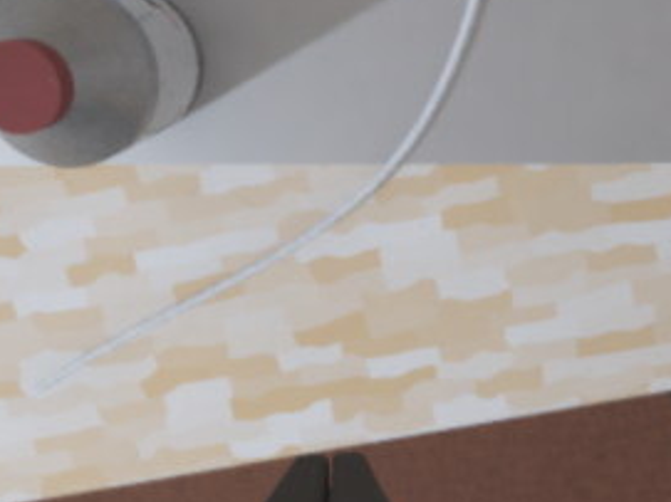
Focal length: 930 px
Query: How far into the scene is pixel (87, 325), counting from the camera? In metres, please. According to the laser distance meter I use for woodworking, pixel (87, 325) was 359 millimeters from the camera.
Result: 0.359 metres
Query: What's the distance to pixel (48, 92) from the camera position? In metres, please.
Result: 0.233 metres
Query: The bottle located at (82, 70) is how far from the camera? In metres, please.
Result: 0.246 metres
